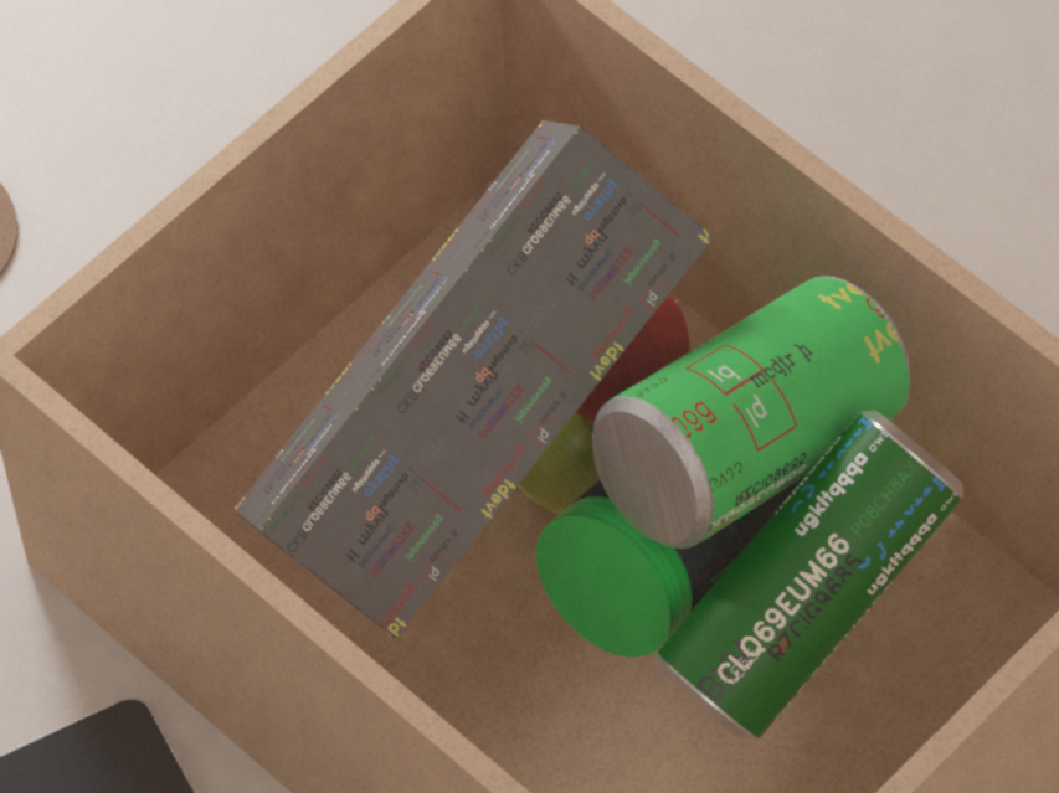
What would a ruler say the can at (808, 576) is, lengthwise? 13 cm.
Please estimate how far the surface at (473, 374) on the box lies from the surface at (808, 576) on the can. 15 cm.
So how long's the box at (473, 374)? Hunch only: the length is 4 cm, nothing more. 20 cm.
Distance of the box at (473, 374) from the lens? 175 cm.
